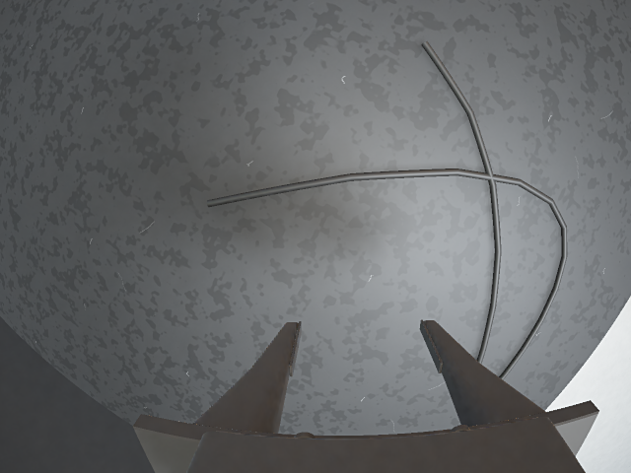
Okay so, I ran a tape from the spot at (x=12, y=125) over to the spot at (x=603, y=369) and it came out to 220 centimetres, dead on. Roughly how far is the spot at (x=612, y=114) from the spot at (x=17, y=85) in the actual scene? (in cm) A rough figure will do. Roughly 54 centimetres.
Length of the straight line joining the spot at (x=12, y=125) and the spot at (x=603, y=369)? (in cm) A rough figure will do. 220 centimetres.
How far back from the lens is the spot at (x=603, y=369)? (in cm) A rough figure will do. Roughly 121 centimetres.
